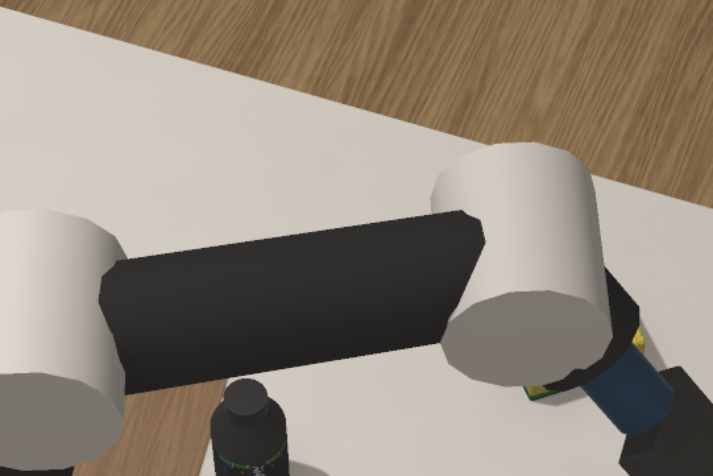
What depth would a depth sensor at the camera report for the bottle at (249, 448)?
1.59 m from the camera.
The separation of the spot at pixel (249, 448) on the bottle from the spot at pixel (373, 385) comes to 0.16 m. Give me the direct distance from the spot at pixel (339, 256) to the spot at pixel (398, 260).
I get 0.03 m.
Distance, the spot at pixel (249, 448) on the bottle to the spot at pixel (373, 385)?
It comes to 0.16 m.
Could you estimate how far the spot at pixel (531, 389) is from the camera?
1.71 m from the camera.
